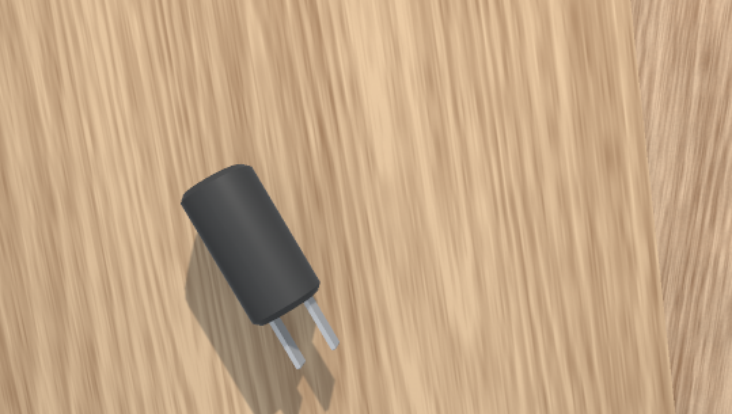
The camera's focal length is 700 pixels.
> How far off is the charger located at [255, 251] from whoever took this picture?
Approximately 0.201 meters
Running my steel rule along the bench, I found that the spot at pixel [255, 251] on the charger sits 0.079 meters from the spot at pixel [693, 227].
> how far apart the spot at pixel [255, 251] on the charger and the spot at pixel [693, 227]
0.079 meters
